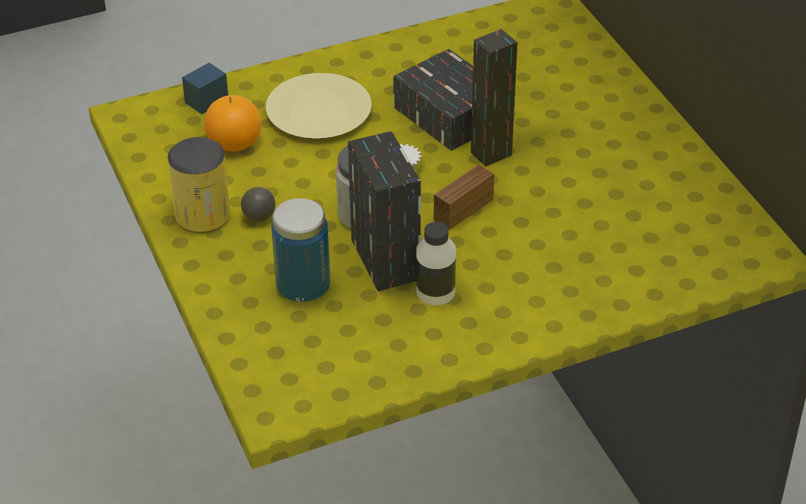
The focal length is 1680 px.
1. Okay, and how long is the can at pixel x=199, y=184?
I make the can at pixel x=199, y=184 about 13 centimetres.
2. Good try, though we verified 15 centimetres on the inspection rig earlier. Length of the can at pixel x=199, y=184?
15 centimetres.
